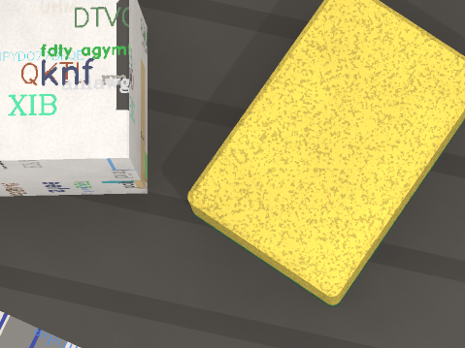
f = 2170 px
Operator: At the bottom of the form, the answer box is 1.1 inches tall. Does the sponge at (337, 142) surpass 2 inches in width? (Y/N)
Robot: Y
